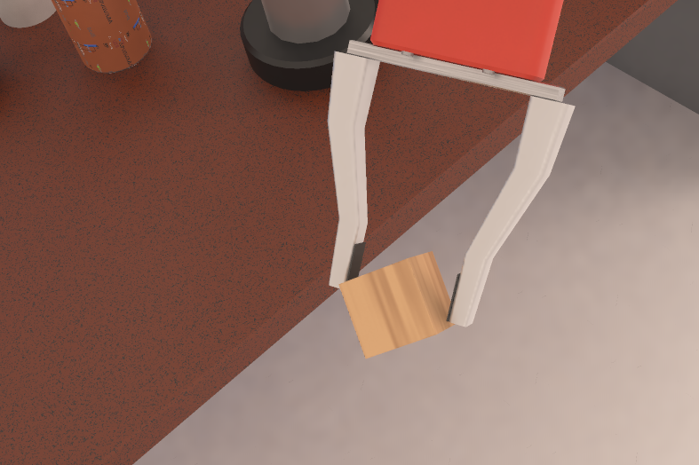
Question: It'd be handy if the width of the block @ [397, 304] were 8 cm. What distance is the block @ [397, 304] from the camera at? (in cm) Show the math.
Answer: Physical size ≈ 4.3 cm
Opposite edges: (352, 321), (445, 287)
Size in pixels = √((445 − 352)² + (321 − 287)²) = 99 px
Focal length ≈ 1030 px
Distance from the camera = focal length × physical size / size in pixels = 1030 × 4.3 / 99 = 44.7 cm
